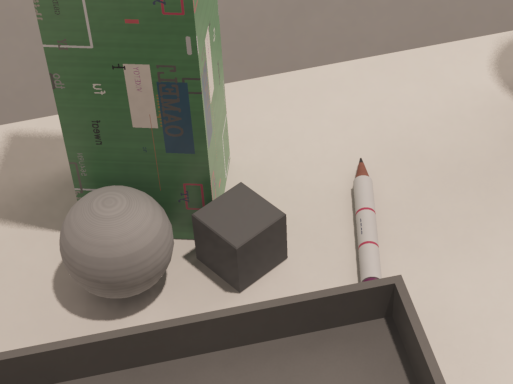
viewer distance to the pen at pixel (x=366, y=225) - 57.8cm
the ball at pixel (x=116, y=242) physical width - 5.5cm
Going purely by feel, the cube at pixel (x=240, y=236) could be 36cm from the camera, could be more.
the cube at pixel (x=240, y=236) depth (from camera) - 54.1cm
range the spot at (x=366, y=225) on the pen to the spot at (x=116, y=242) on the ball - 13.6cm
